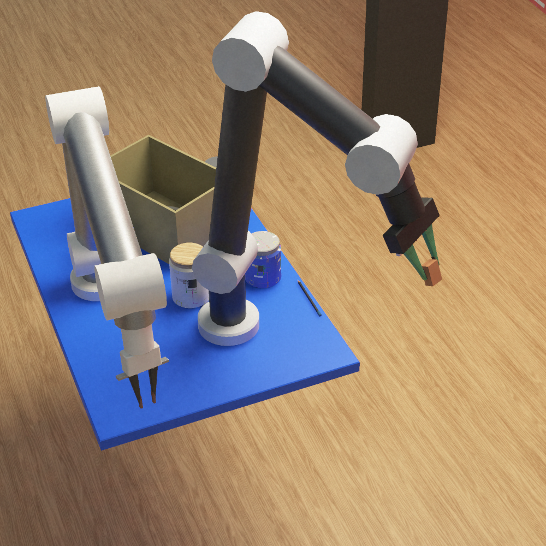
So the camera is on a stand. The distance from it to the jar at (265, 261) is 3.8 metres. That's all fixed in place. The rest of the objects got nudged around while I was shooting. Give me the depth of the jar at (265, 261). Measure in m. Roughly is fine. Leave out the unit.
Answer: 3.8
